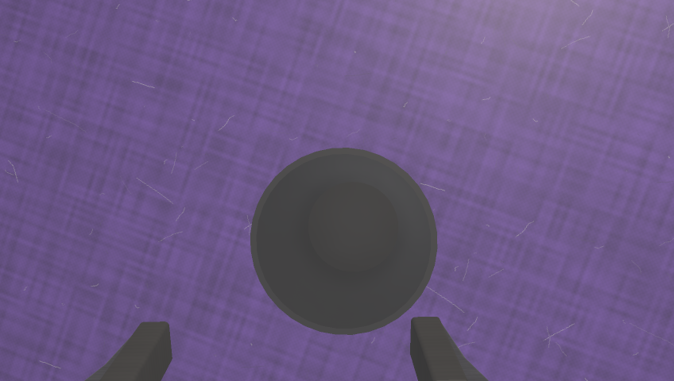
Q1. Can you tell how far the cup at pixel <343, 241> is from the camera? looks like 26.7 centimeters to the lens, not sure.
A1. 32.1 centimeters

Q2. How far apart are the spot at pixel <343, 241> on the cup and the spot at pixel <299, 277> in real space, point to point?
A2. 5 centimeters

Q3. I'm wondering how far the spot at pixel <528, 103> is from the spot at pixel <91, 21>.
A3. 28.6 centimeters

